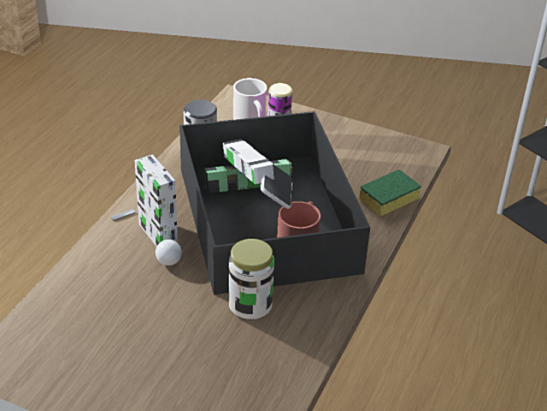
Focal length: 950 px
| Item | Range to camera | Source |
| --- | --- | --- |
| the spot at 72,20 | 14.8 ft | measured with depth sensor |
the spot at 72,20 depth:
14.8 ft
